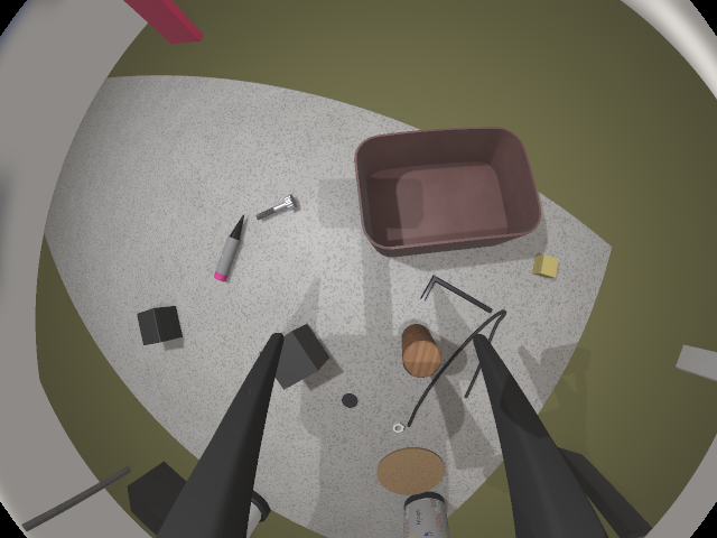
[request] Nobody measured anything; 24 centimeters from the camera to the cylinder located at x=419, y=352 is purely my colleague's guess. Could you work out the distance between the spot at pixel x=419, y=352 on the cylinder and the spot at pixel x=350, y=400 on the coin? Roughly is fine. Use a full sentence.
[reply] A string stretched from the spot at pixel x=419, y=352 on the cylinder to the spot at pixel x=350, y=400 on the coin would measure 14 centimeters.
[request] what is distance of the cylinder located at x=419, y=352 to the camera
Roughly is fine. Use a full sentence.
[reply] The distance from the camera to the cylinder located at x=419, y=352 is 21 centimeters.
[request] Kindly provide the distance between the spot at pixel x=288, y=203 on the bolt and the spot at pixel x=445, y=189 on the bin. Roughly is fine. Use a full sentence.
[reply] Measured in 3D, the distance from the spot at pixel x=288, y=203 on the bolt to the spot at pixel x=445, y=189 on the bin is 19 centimeters.
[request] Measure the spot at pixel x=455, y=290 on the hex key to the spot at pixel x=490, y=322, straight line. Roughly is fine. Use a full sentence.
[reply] The vector from the spot at pixel x=455, y=290 on the hex key to the spot at pixel x=490, y=322 has a length of 6 centimeters.
